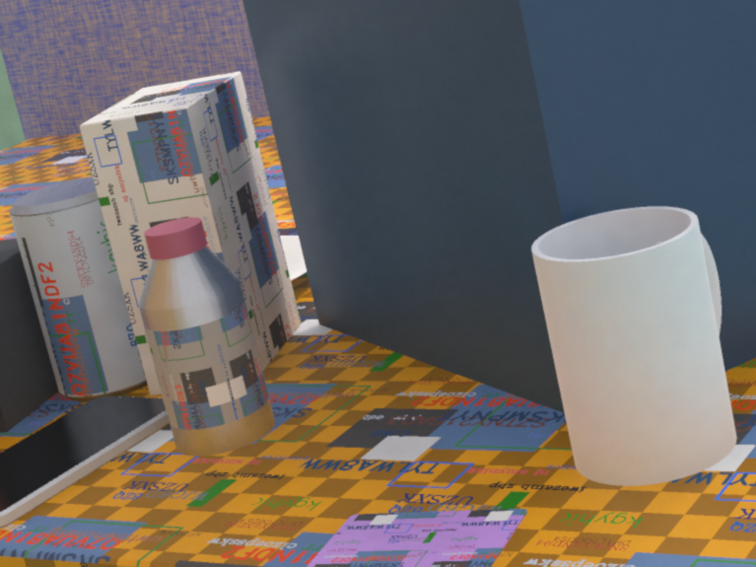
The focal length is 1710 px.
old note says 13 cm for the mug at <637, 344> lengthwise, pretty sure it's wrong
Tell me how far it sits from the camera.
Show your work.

Actual span ~ 12.7 cm
Edges: (614, 211), (668, 480)
Apparent span = sqrt((668 - 614)**2 + (480 - 211)**2) = 274 px
Depth = focal length * actual span / apparent span = 1710 * 12.7 / 274 = 79.3 cm
